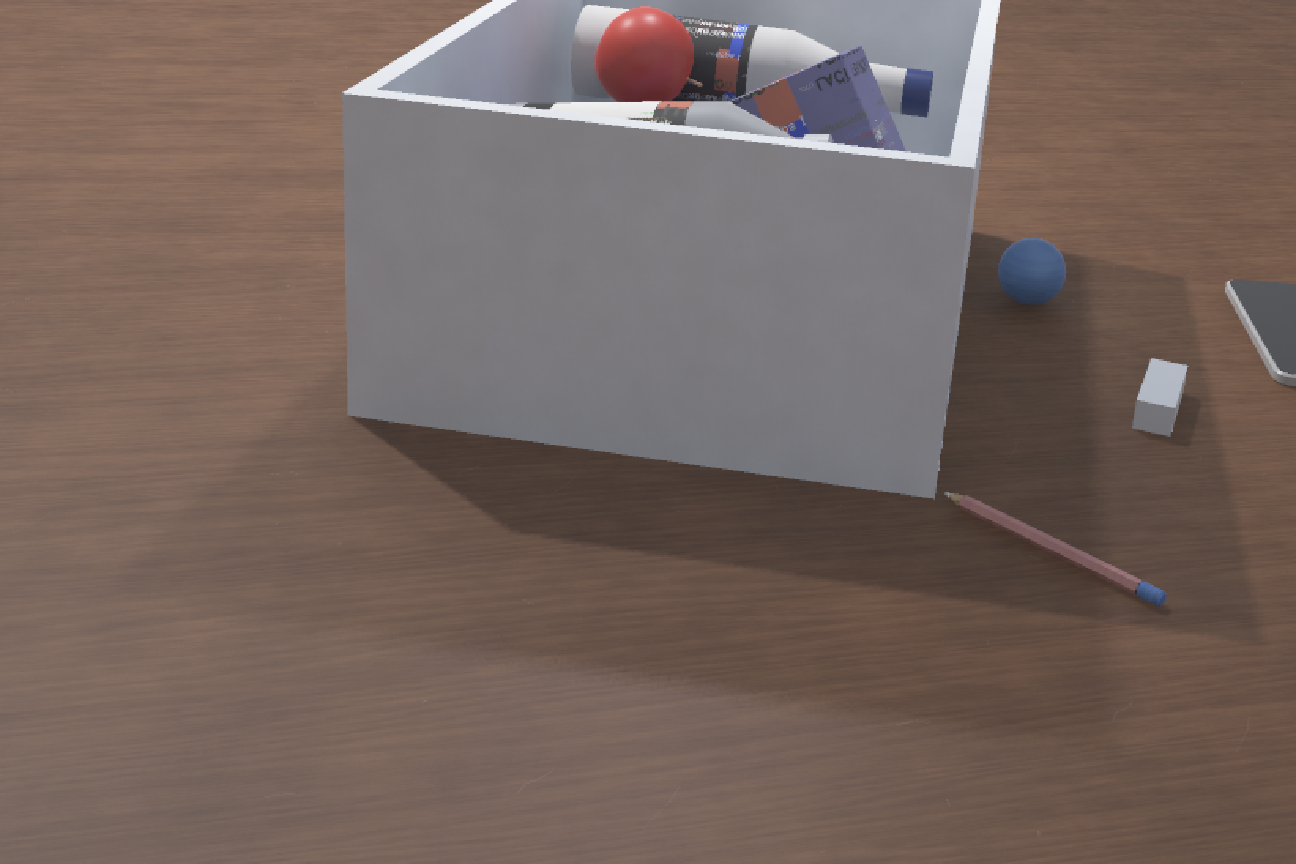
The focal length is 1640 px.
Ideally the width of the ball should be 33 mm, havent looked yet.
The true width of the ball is 41 mm.
